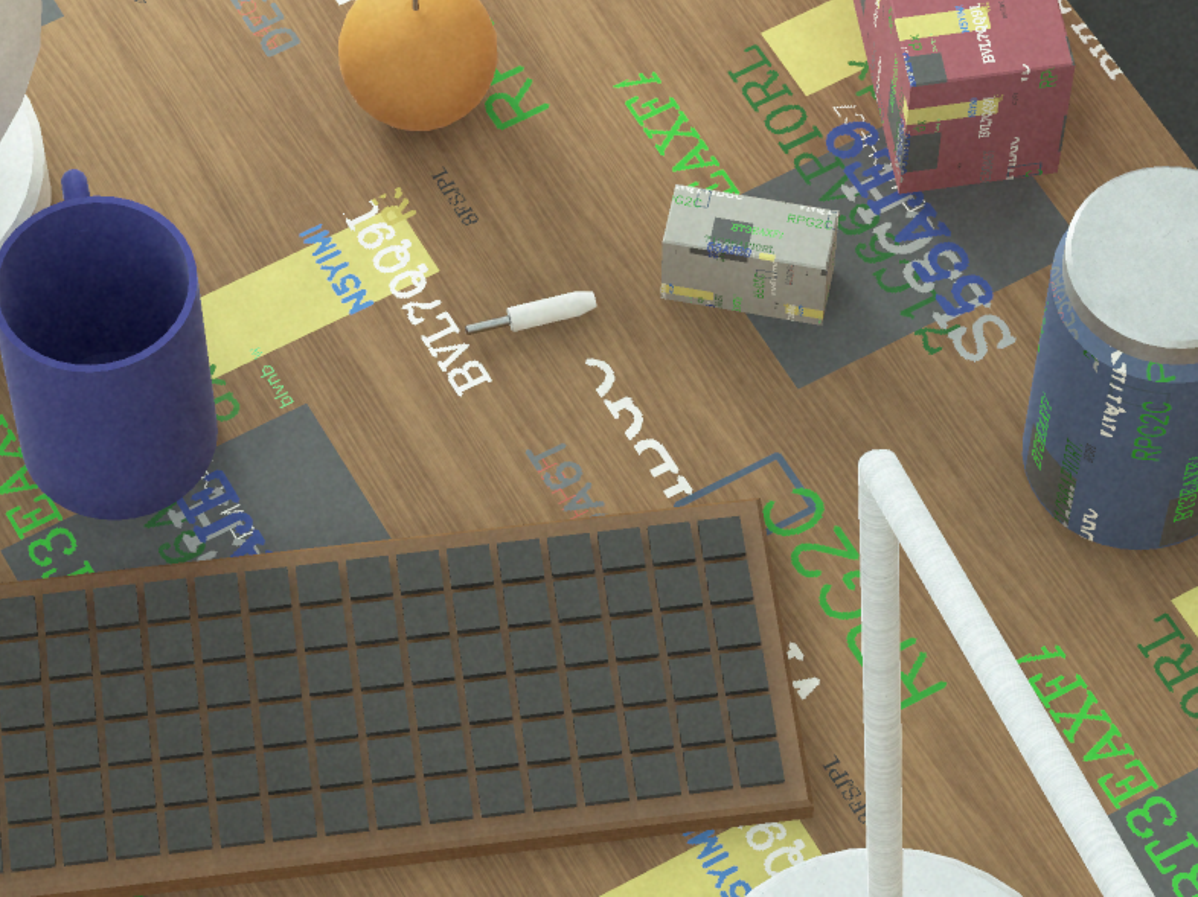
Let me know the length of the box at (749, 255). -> About 0.07 m.
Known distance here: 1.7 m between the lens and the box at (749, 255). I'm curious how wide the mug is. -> About 0.07 m.
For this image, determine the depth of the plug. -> About 1.73 m.
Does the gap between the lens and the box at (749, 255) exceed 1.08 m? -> Yes.
